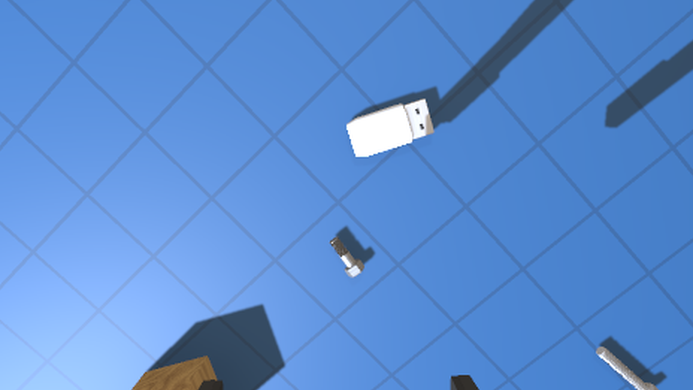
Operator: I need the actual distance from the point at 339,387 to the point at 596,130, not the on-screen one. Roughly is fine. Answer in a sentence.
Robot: The distance from the point at 339,387 to the point at 596,130 is 0.21 m.
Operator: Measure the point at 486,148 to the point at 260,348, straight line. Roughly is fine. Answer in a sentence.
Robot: From the point at 486,148 to the point at 260,348 it is 0.18 m.
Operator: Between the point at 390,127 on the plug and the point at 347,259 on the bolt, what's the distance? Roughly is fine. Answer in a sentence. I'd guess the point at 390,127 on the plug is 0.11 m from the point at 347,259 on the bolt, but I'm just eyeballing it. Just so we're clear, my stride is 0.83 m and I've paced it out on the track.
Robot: The vector from the point at 390,127 on the plug to the point at 347,259 on the bolt has a length of 0.08 m.
